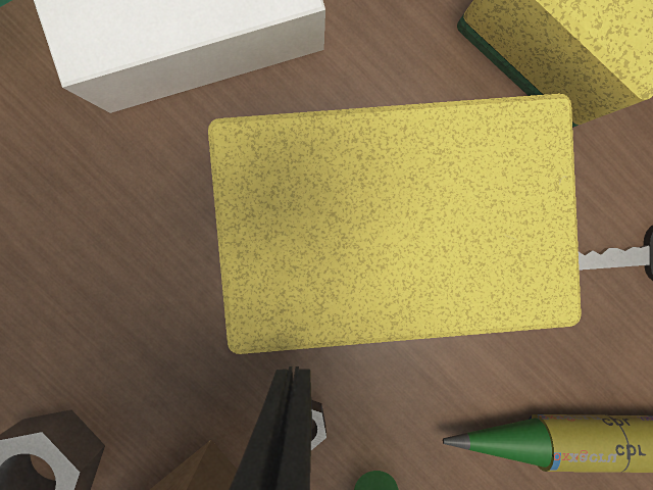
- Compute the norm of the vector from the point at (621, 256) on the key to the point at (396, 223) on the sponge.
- About 9.5 centimetres.
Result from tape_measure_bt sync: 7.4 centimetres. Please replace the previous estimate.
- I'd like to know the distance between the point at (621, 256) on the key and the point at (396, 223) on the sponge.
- 7.4 centimetres.
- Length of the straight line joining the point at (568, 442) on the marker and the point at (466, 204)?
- About 7.1 centimetres.
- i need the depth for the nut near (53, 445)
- About 10.7 centimetres.
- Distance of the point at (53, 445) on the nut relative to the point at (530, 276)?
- About 12.8 centimetres.
